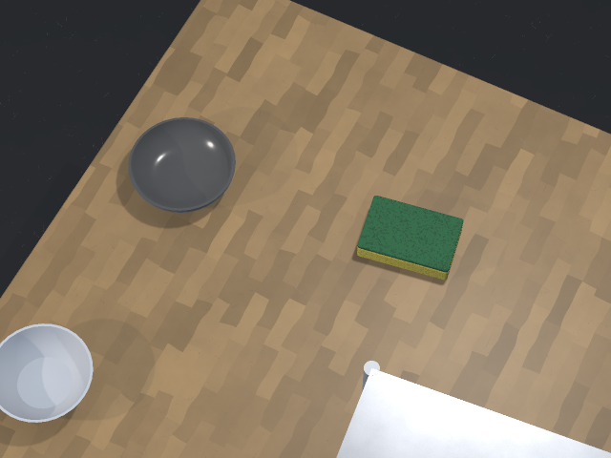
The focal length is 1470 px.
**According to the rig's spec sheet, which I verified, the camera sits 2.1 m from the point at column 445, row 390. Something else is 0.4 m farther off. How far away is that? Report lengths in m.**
2.5 m

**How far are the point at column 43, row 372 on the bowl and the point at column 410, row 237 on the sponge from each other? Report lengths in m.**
approximately 0.57 m

